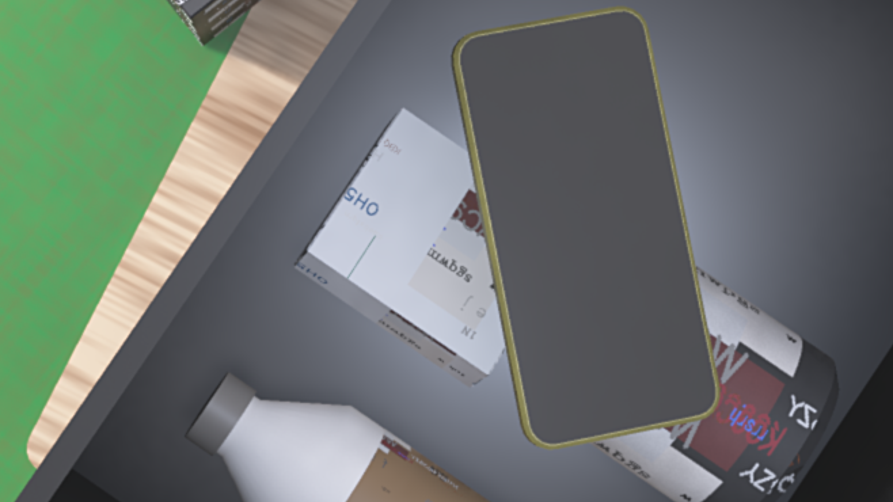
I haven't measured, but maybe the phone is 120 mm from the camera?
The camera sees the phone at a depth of 879 mm.
